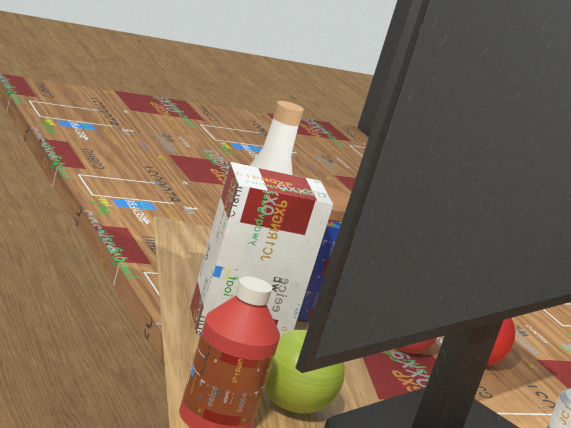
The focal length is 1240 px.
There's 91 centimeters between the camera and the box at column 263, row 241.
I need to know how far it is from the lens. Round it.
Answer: Based on your figure, 91 centimeters.
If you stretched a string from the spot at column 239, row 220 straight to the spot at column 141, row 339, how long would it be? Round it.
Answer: Straight line: 130 centimeters.
